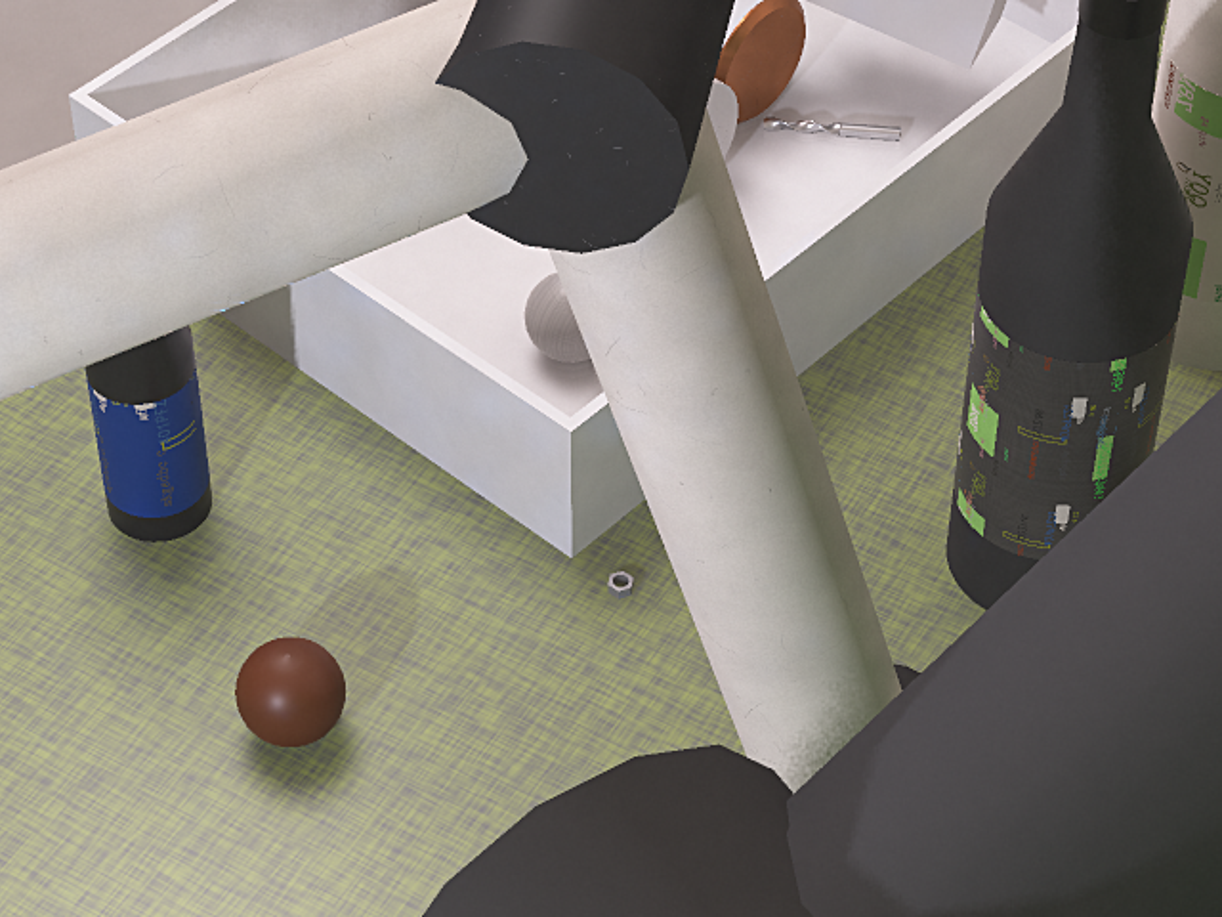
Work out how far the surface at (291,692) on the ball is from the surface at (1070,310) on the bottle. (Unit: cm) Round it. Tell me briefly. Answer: It's about 33cm.
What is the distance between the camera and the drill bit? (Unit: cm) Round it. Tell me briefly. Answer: Maybe 151cm.
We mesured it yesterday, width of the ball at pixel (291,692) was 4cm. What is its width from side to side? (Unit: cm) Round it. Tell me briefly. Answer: 4cm, as you mentioned.
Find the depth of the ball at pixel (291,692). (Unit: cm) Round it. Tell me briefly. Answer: That's 119cm.
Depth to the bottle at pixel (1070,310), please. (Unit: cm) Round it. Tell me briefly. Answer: That's 114cm.
